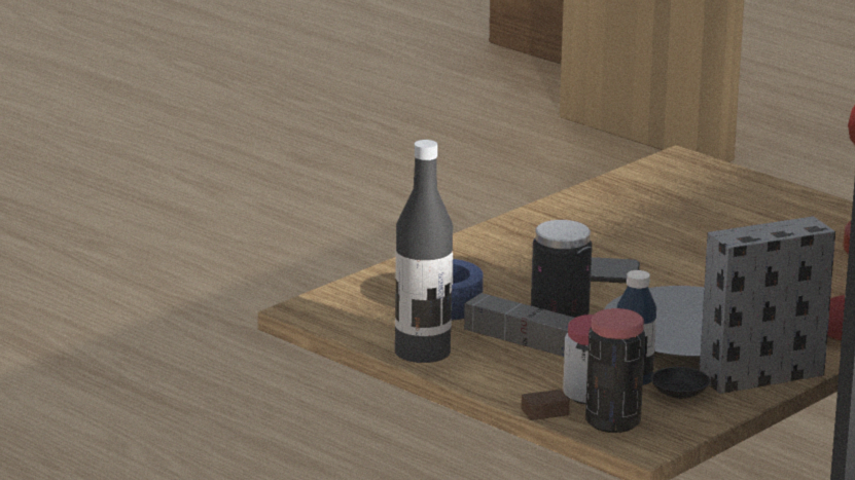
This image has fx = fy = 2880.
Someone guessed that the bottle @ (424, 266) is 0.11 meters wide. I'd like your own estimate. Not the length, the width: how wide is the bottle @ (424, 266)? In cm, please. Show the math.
Depth ≈ 383.7 cm
Endpoints: (396, 251), (452, 251)
Size in pixels = 452 - 396 = 56 px
Real size = depth · size in pixels / focal length = 383.7 · 56 / 2880 = 7.5 cm
